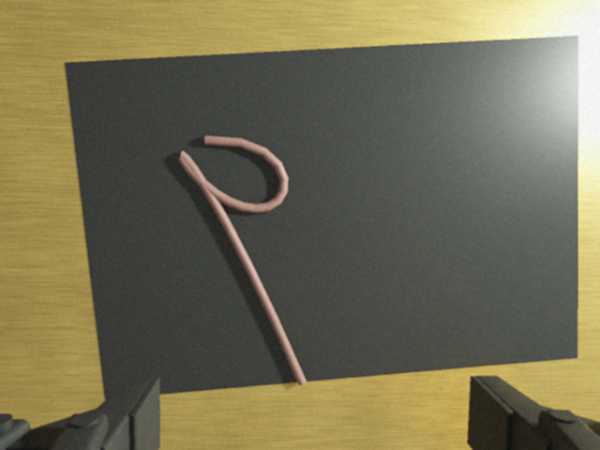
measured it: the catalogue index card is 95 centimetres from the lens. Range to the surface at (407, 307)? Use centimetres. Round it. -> 35 centimetres.
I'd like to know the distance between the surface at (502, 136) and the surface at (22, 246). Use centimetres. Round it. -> 37 centimetres.
